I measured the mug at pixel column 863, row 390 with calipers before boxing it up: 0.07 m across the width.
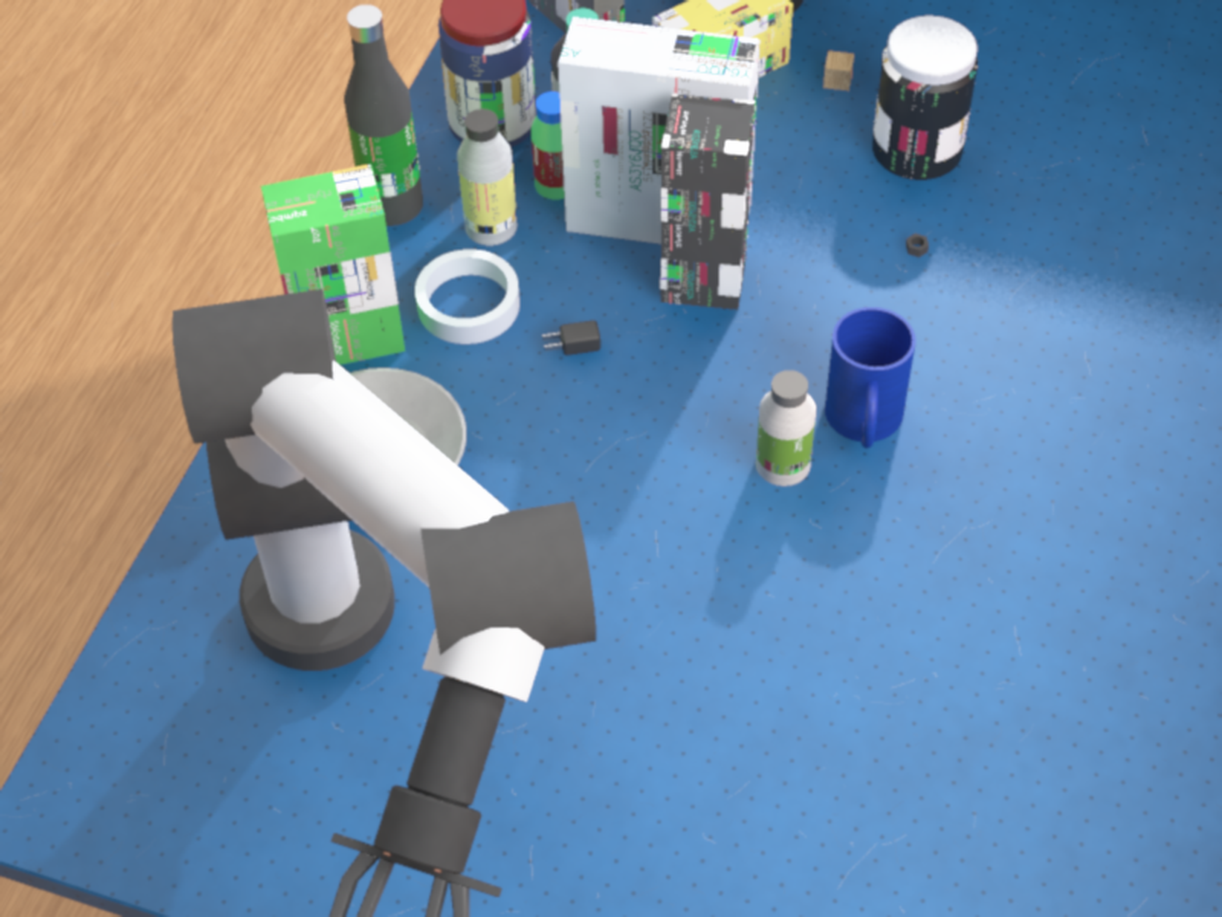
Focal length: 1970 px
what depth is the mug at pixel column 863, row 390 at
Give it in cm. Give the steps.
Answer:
Actual size = 7.0 cm (as stated)
Edge pixels: (828, 371), (907, 382)
Size in the image = sqrt((907 - 828)**2 + (382 - 371)**2) = 80 px
Depth = focal length * actual size / size in the image = 1970 * 7.0 / 80 = 172.4 cm
